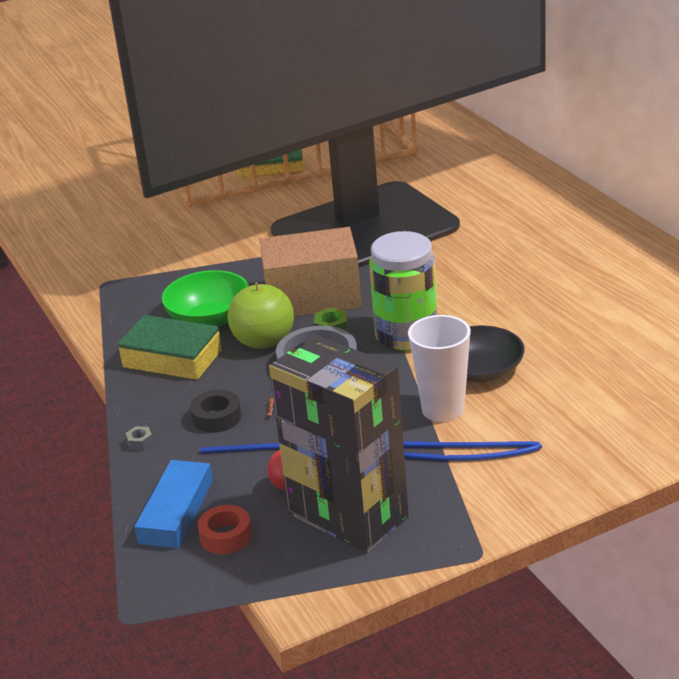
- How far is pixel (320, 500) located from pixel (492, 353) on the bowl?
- Roughly 35 cm.
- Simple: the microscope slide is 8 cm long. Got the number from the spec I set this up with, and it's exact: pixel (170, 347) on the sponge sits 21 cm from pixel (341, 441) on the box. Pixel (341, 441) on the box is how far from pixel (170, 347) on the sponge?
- The stated value is 21 cm.
